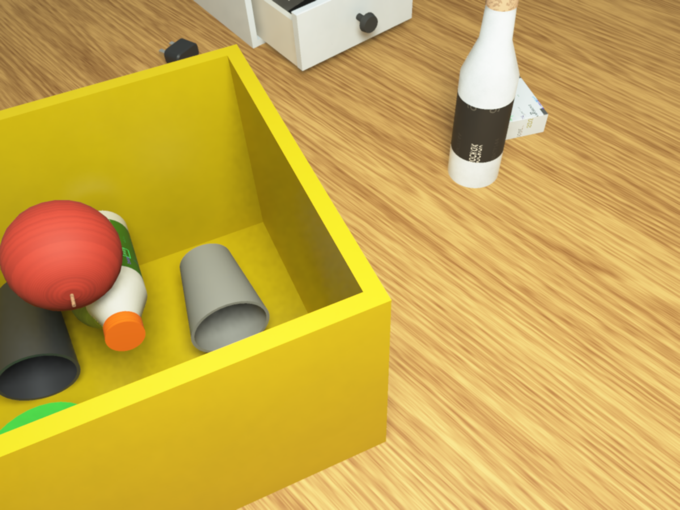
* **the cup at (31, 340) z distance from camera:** 53.6 centimeters
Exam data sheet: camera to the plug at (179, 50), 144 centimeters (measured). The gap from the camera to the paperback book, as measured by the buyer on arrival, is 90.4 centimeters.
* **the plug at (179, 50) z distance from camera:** 144 centimeters
